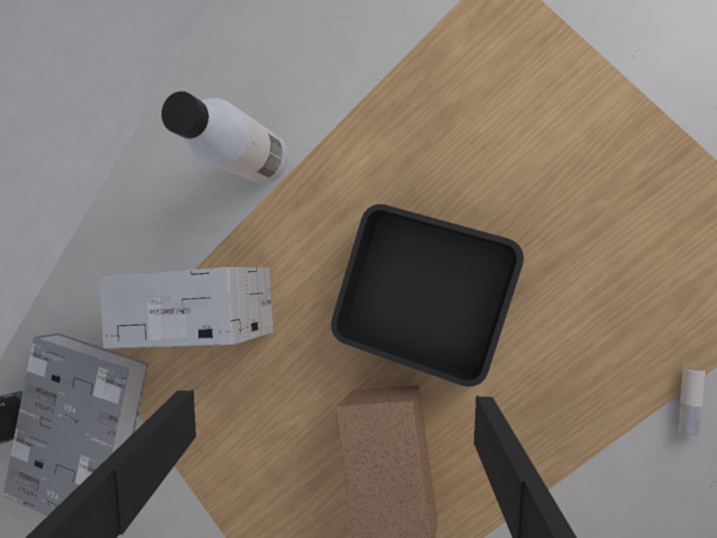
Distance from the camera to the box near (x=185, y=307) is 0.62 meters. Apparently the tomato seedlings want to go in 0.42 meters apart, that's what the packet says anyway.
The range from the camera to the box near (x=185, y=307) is 0.62 meters.
